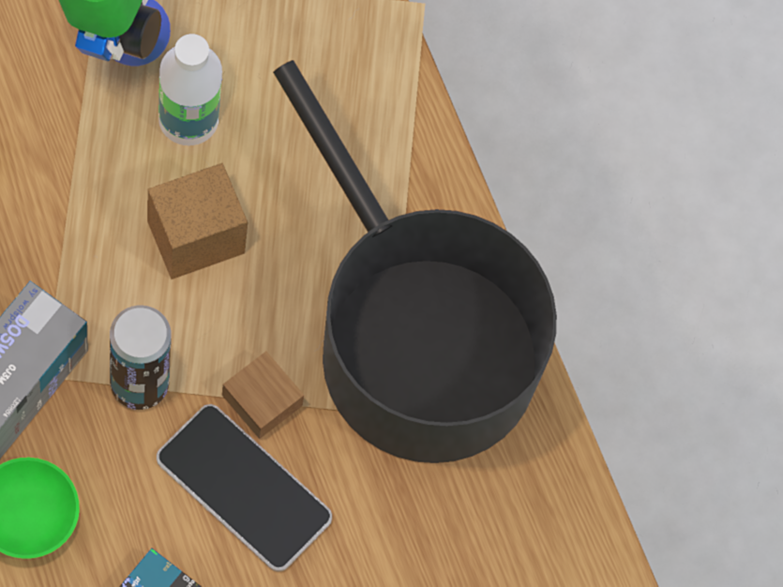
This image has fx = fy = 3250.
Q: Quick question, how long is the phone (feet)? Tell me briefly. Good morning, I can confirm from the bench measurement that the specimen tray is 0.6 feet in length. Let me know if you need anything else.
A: The true length of the phone, not its pixel size, is 0.5 feet.
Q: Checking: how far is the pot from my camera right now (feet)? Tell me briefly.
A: The z-distance from the camera to the pot is 9.6 feet.
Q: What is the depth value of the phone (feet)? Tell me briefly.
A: The depth of the phone is 9.4 feet.
